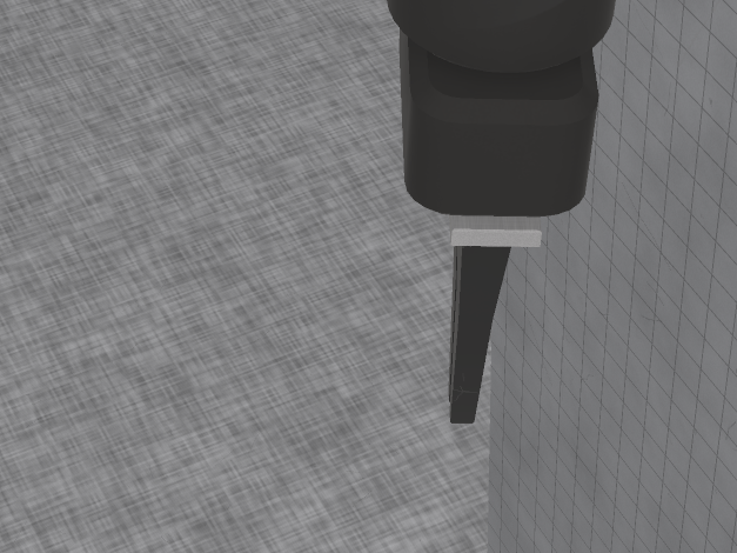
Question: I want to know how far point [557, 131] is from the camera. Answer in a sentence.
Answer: The distance from the camera to point [557, 131] is 543 millimeters.

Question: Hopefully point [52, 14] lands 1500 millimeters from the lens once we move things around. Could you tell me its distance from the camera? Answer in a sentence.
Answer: The distance from the camera to point [52, 14] is 2586 millimeters.

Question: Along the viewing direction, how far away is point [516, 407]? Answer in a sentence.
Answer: The scene depth at point [516, 407] is 1186 millimeters.

